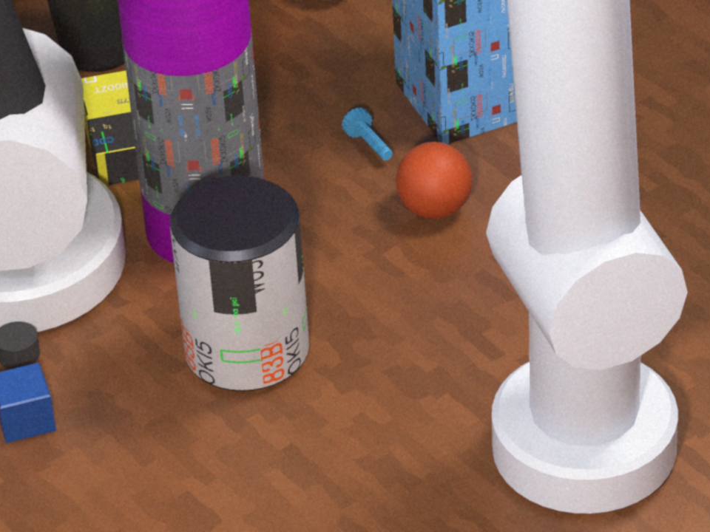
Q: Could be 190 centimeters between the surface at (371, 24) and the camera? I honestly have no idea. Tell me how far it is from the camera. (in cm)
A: 208 centimeters
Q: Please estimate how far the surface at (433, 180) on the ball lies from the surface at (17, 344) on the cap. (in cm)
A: 27 centimeters
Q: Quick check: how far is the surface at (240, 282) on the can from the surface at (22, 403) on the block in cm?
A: 15 centimeters
